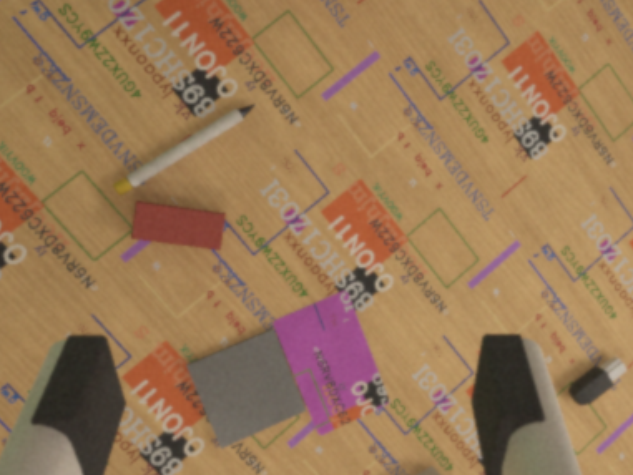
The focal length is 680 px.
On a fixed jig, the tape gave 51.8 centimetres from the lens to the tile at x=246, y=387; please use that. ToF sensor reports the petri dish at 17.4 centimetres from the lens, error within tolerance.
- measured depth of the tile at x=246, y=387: 51.8 centimetres
